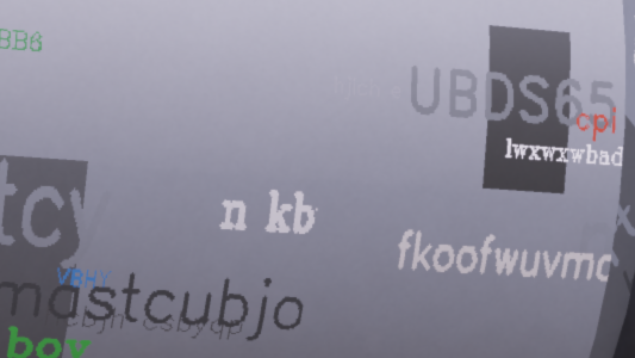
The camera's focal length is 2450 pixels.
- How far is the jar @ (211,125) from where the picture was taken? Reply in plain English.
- The jar @ (211,125) sits about 24.8 cm away.
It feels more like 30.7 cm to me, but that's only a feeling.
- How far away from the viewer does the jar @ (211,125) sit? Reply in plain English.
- It's about 24.8 cm away.
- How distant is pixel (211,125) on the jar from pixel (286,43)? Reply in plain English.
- That's roughly 1.2 cm.
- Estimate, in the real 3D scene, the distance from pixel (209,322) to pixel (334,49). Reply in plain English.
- Roughly 3.1 cm.
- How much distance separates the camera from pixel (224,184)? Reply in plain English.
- Depth: 24.9 cm.
